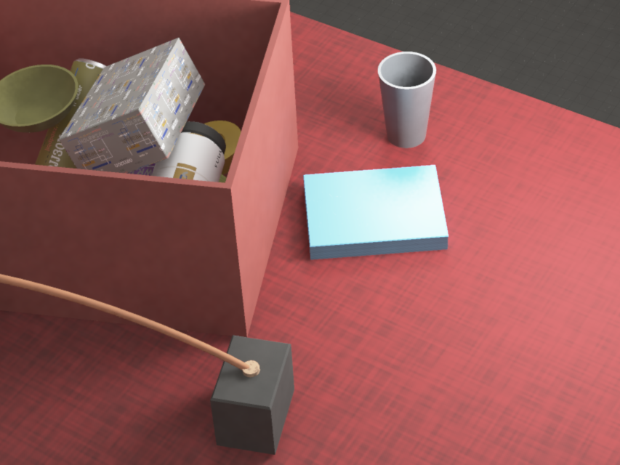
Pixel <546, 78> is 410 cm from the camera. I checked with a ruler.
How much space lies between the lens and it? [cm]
410 cm.
